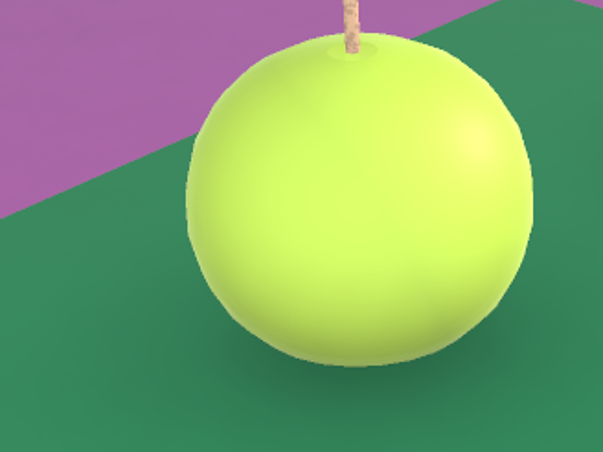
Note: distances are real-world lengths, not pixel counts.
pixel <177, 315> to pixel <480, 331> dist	2 inches
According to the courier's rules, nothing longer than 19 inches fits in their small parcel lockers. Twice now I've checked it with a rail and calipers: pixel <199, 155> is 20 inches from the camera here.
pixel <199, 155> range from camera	20 inches
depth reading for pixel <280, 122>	19 inches
